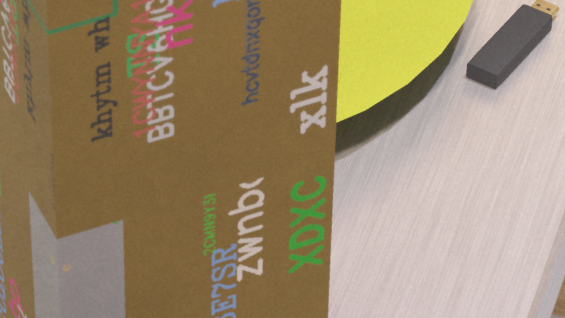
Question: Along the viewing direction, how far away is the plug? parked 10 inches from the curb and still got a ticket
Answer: Seen from the camera, the plug lies at a depth of 34.7 inches.

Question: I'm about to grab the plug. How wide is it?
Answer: The plug has a width of 0.5 inches.

